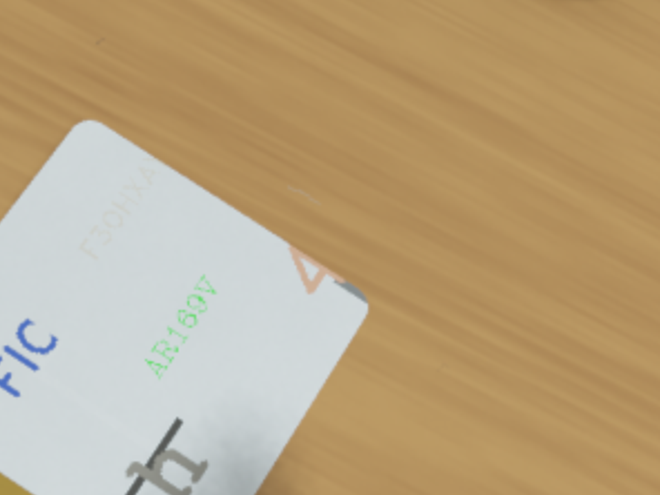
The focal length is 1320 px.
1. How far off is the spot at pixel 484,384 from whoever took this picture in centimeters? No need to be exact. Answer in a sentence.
That's 20 centimetres.
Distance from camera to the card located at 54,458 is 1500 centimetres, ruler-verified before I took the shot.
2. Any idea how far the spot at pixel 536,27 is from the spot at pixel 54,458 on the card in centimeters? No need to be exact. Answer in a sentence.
I get 11 centimetres.
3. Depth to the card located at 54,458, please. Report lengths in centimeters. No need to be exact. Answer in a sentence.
About 19 centimetres, going by the photo. Is 1500 centimetres a typo?
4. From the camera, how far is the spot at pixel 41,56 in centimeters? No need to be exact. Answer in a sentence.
It's 21 centimetres away.
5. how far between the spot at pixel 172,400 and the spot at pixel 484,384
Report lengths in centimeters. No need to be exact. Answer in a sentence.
I'd say 5 centimetres.
